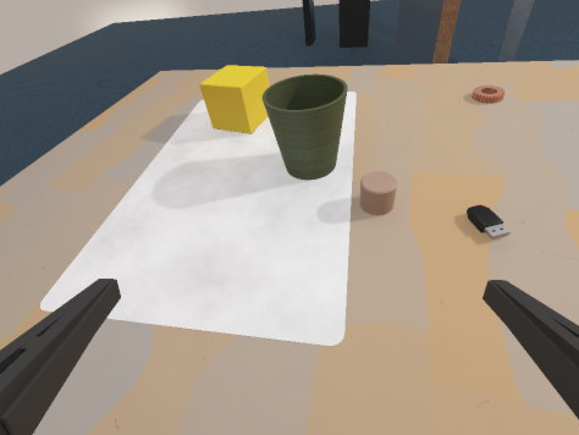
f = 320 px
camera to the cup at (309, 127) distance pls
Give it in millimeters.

263 mm

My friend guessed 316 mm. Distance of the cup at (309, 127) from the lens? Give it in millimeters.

263 mm

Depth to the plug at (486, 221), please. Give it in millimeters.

239 mm

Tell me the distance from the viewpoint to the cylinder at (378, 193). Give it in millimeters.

251 mm

